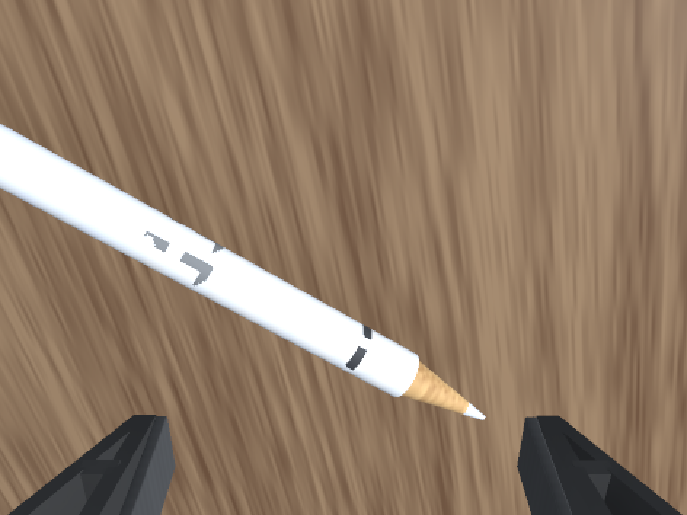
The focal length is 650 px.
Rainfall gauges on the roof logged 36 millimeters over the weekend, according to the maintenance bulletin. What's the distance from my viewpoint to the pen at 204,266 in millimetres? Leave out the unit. 87
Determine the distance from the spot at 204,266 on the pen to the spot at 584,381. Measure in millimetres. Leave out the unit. 61
